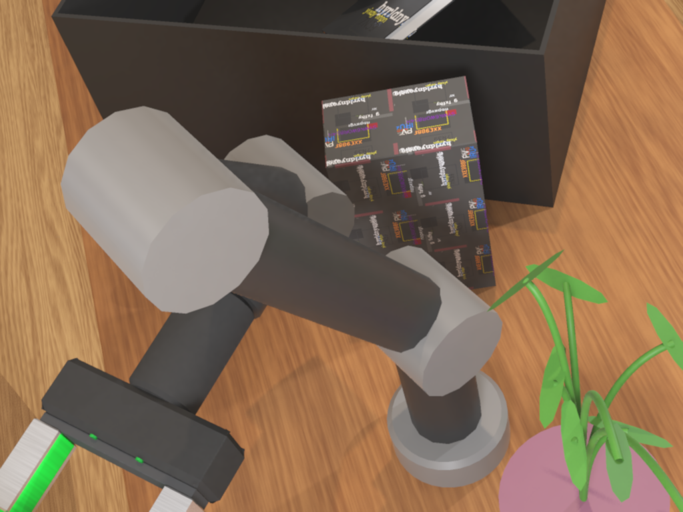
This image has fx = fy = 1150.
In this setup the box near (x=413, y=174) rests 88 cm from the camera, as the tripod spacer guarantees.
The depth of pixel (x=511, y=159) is 100 cm.
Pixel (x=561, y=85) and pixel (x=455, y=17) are 25 cm apart.
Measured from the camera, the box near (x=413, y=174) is 88 cm away.
